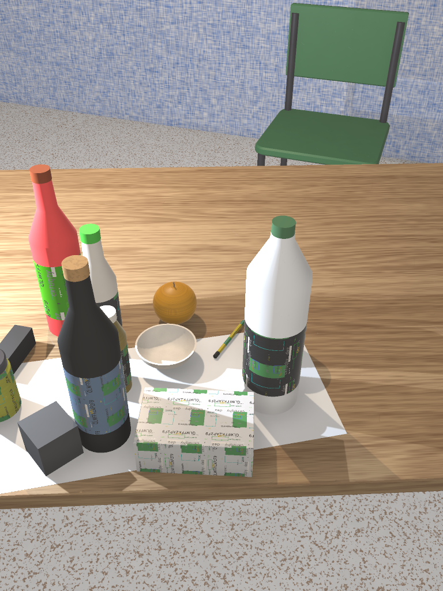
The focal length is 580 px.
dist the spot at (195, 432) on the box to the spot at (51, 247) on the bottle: 36.7 cm
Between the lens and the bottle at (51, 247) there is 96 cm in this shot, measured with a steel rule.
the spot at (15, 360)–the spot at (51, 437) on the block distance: 23.3 cm
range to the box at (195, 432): 82.6 cm
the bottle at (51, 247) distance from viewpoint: 96 cm
